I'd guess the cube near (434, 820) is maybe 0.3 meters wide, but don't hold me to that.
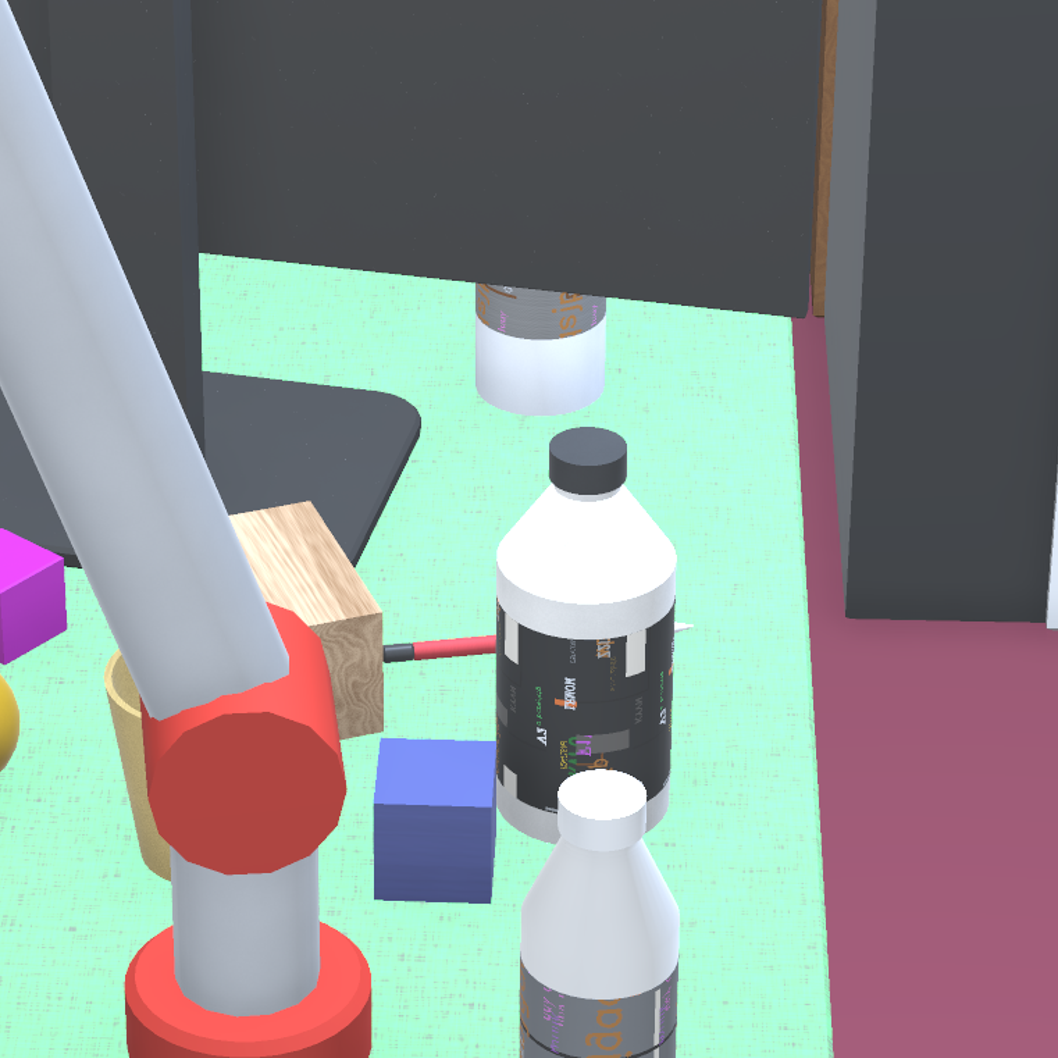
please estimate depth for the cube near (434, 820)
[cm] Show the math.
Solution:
Real size ≈ 4.7 cm
Endpoints: (373, 820), (495, 820)
Size in the image = 495 − 373 = 122 px
Focal length ≈ 4590 px
Distance from the camera = focal length × real size ÷ size in the image = 4590 × 4.7 ÷ 122 = 176.8 cm
